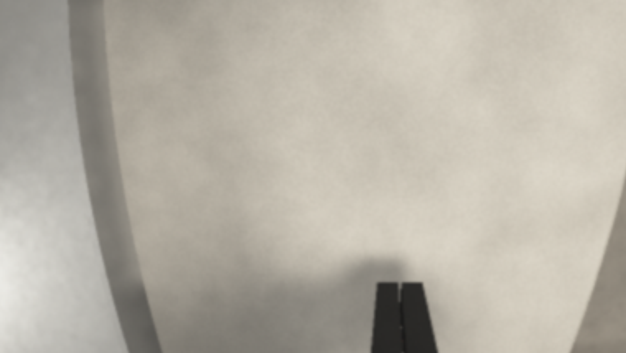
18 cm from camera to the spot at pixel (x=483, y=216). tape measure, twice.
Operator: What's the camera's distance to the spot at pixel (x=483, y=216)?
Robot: Depth: 18 cm.
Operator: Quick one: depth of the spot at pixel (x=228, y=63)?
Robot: It's 18.5 cm away.
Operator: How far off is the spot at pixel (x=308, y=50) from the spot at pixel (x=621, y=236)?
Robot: I get 98.8 cm.
